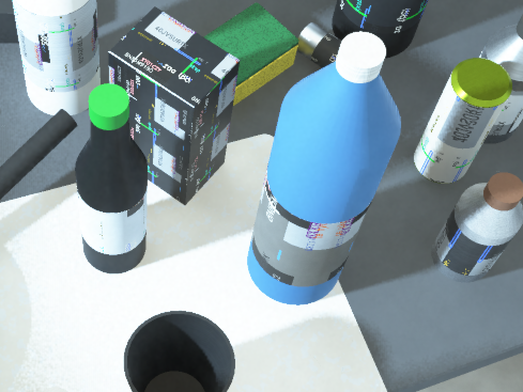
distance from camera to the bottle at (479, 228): 84.1 centimetres
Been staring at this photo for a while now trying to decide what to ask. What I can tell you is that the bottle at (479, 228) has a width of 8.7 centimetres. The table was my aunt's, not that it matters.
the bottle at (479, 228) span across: 8.7 centimetres
